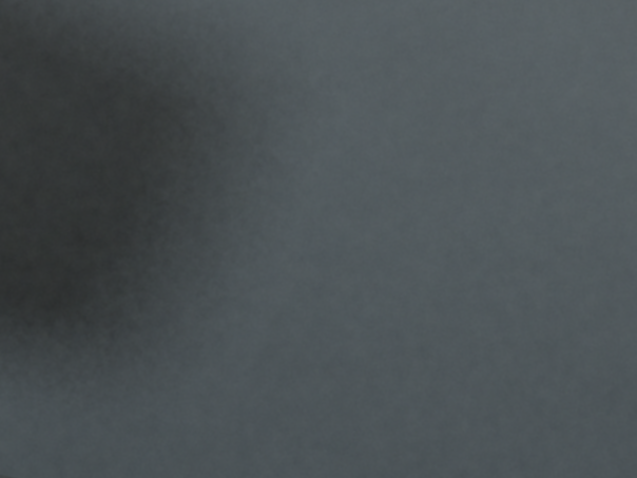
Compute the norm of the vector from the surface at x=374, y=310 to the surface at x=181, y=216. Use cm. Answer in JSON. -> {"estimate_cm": 3.3}
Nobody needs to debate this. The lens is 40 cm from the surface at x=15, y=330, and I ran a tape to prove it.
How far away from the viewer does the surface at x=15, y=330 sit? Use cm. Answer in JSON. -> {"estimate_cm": 40}
